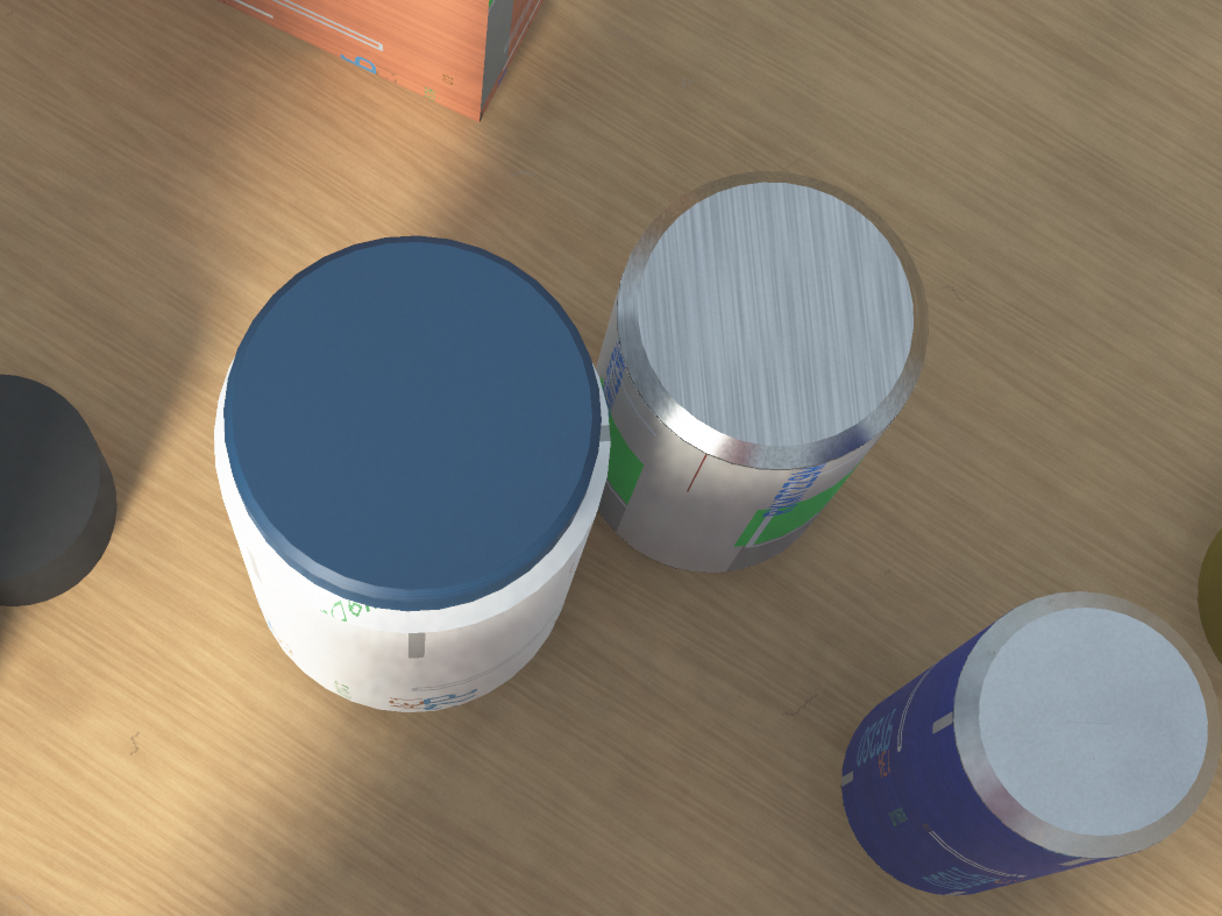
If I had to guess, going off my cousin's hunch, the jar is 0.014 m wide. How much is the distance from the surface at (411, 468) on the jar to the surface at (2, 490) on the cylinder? 0.15 m
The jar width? 0.08 m
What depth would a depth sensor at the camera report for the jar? 0.467 m
